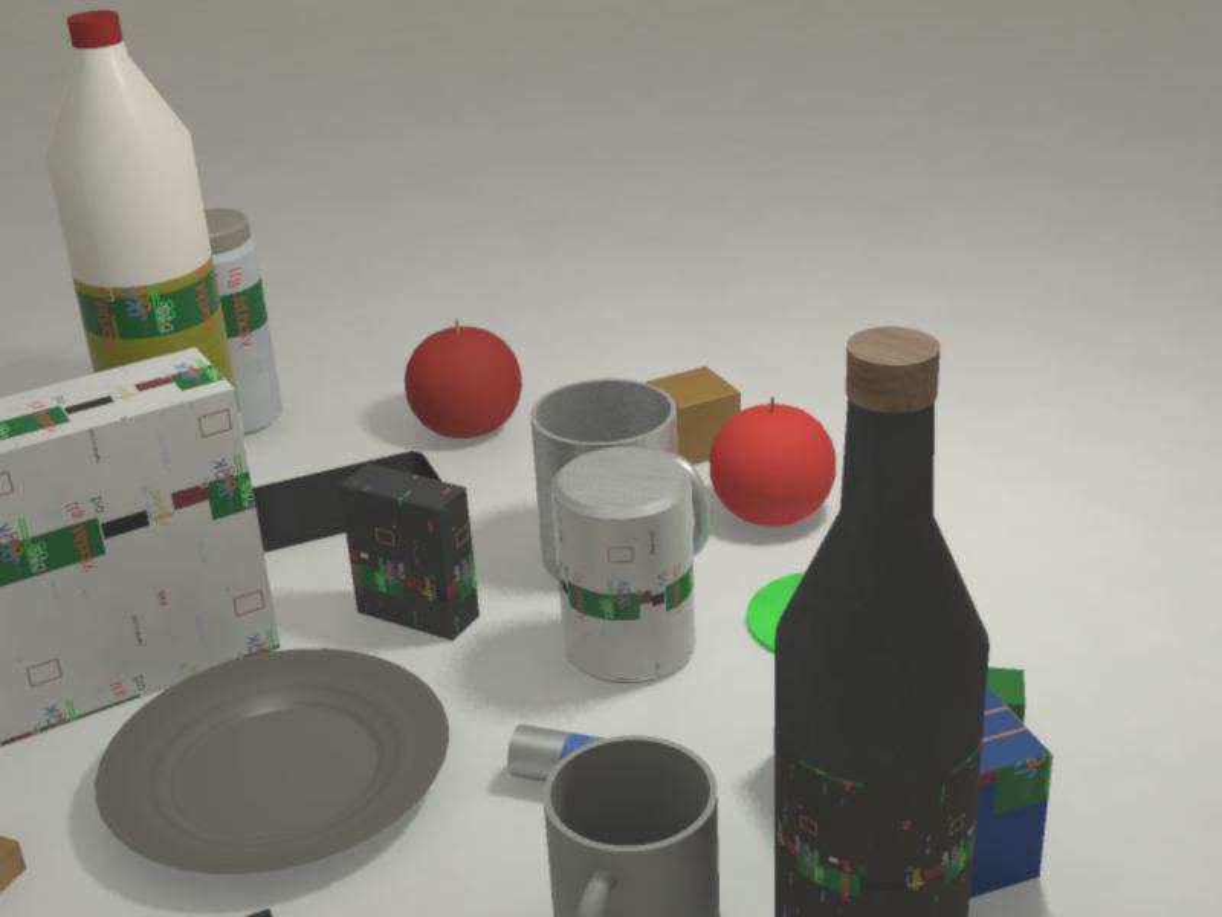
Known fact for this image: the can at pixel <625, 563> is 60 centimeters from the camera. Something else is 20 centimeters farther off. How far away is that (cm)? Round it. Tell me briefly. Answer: That would be 80 centimeters.
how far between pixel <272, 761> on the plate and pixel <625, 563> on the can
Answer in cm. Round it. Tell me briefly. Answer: It comes to 15 centimeters.
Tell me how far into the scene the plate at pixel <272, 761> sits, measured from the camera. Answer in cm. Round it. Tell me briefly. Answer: The camera is 59 centimeters from the plate at pixel <272, 761>.
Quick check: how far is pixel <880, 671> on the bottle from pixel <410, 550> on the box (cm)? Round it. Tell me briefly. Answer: 30 centimeters
